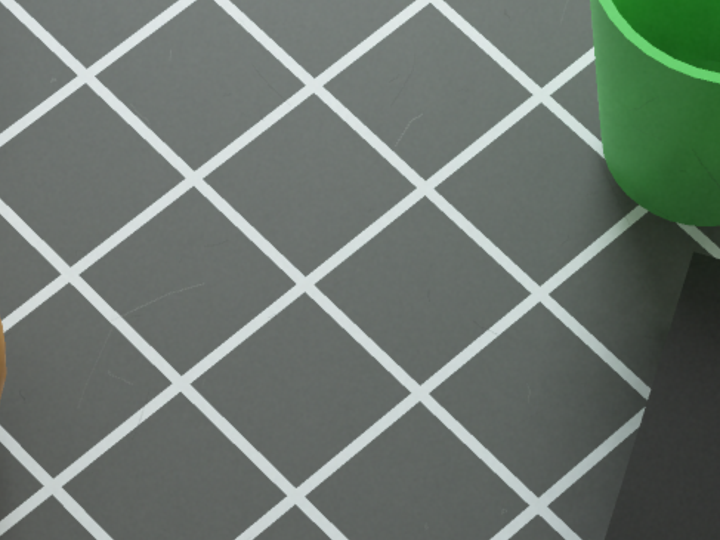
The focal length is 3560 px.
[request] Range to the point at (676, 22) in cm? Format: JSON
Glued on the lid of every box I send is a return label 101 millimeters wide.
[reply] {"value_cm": 101.1}
